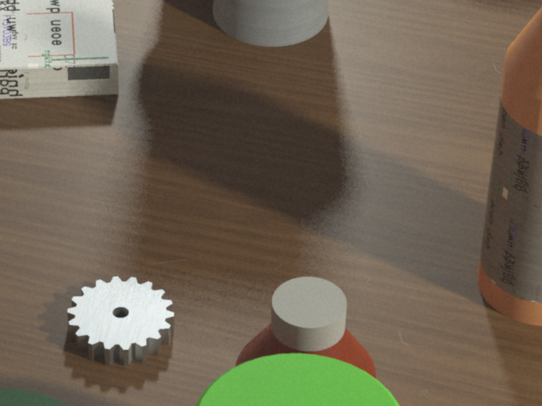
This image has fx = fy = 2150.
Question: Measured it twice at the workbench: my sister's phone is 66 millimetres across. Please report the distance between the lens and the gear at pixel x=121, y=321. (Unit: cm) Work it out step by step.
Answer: Actual size ≈ 5.0 cm
Edges: (68, 321), (173, 321)
Apparent size = 173 - 68 = 105 px
Depth = focal length · actual size / apparent size = 2150 · 5.0 / 105 = 102.4 cm
